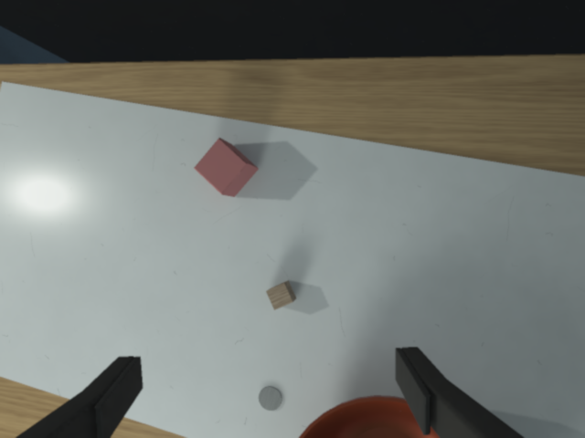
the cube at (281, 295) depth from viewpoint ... 39 cm
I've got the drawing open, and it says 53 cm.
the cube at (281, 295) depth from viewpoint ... 53 cm
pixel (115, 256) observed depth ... 61 cm
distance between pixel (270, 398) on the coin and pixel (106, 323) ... 26 cm
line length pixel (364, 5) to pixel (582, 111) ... 79 cm
